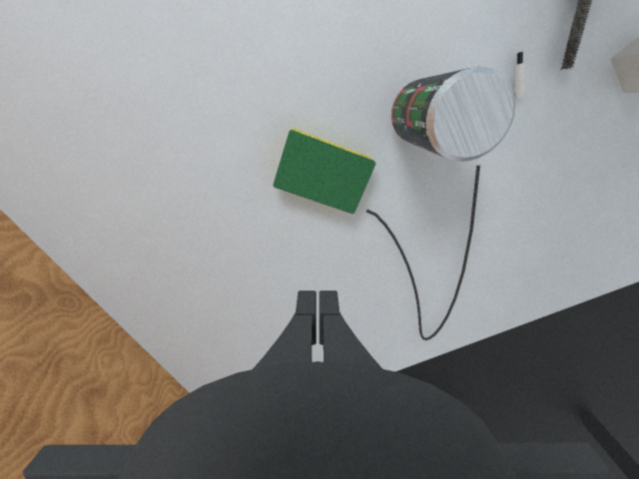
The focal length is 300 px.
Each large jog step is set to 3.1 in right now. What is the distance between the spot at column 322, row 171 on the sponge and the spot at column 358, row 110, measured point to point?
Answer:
3.1 in.
